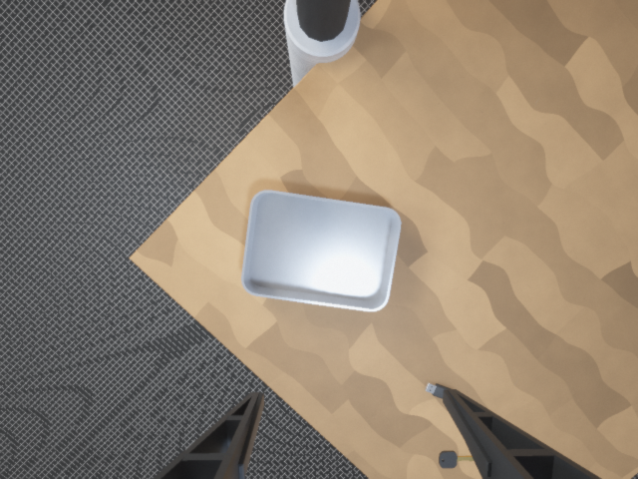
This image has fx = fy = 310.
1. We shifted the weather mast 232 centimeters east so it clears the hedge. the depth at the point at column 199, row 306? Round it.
42 centimeters.
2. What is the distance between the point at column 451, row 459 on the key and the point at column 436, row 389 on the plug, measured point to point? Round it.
11 centimeters.
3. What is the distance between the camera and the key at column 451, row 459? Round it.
45 centimeters.
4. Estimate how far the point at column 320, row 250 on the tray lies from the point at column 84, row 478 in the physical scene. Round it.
171 centimeters.
